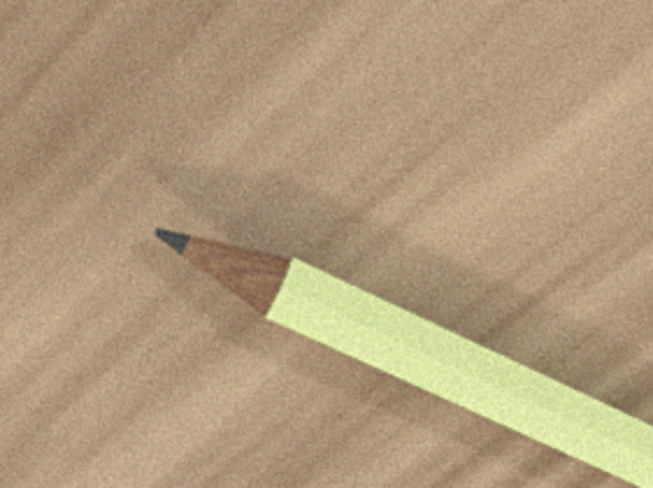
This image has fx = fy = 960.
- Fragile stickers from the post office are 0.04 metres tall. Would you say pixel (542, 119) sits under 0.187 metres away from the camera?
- yes
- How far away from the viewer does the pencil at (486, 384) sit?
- about 0.13 metres
